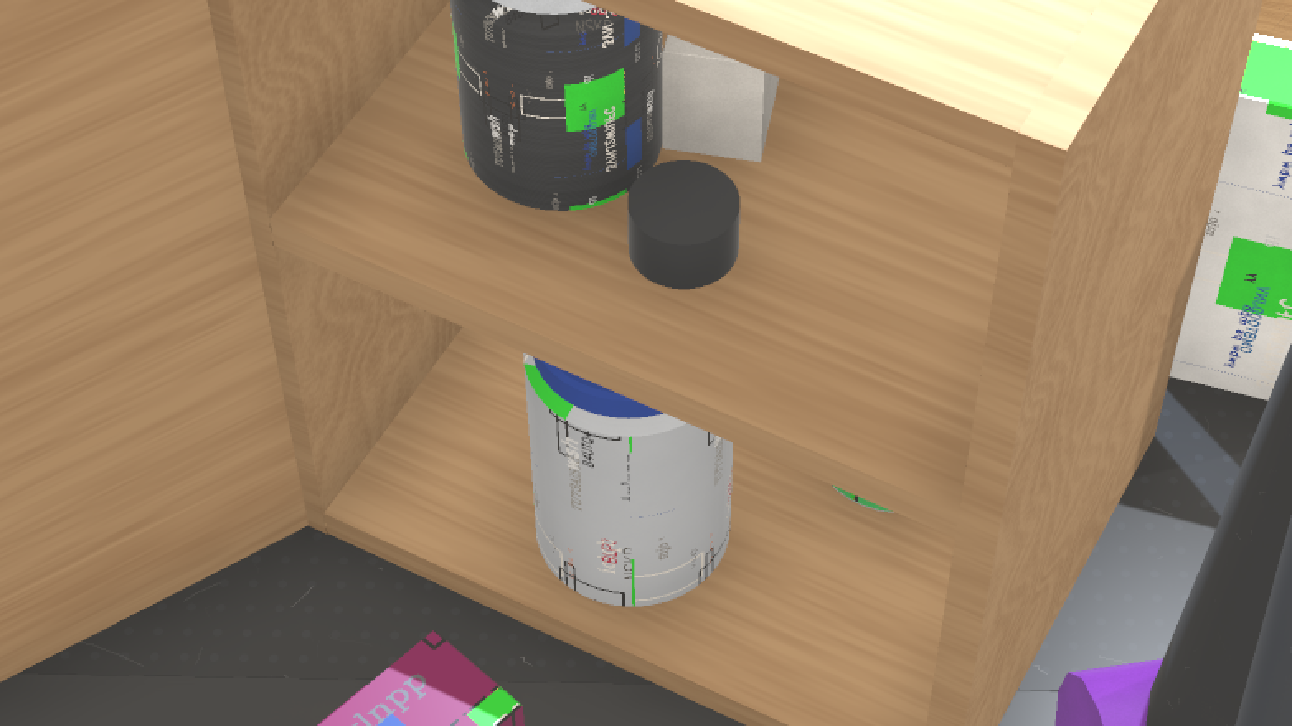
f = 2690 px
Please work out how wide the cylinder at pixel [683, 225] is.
About 39 millimetres.
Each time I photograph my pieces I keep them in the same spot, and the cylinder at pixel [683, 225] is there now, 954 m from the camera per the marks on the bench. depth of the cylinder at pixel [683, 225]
I think there's been a mix-up: it looks like 954 millimetres, not 954 m.
